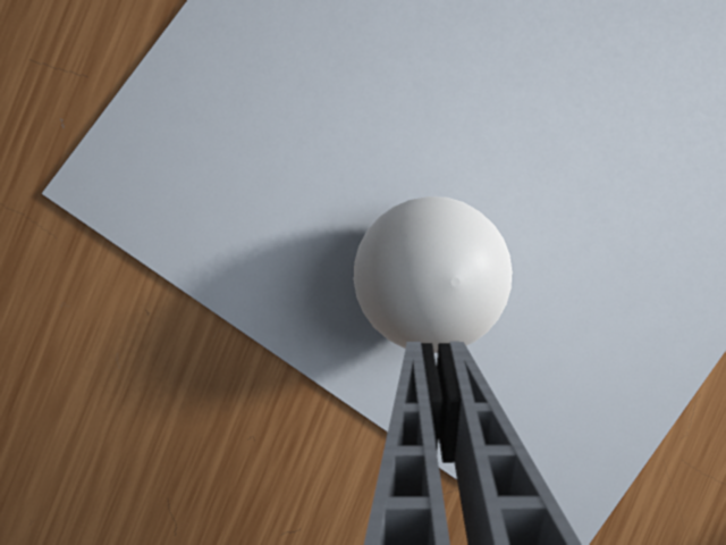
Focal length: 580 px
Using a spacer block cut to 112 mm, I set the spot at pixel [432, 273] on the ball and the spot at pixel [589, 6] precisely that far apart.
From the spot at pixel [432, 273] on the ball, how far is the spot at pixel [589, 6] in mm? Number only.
112
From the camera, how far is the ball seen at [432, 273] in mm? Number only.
139
